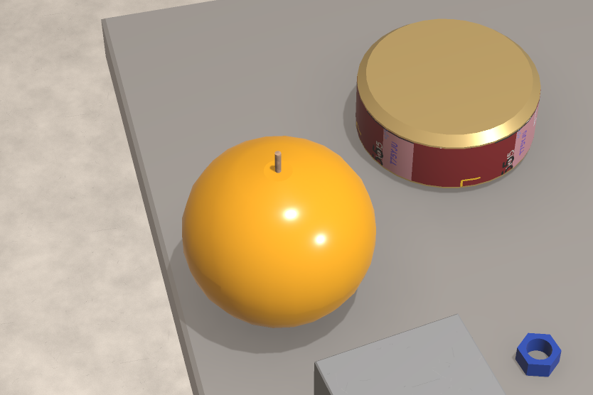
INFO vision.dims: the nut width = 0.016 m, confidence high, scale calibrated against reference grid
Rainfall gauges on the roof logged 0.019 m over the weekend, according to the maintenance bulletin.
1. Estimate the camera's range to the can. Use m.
0.64 m
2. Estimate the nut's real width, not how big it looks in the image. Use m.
0.016 m
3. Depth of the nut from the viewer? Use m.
0.595 m
